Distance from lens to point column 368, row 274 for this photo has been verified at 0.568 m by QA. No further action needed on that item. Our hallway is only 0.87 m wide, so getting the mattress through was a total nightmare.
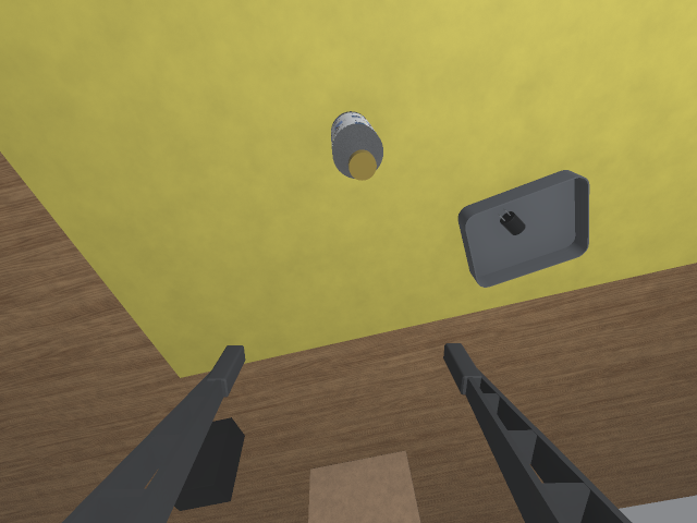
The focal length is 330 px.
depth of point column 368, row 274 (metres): 0.568
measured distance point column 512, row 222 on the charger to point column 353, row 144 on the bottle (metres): 0.314
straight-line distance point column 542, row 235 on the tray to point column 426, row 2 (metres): 0.387
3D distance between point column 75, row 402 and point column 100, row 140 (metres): 2.012
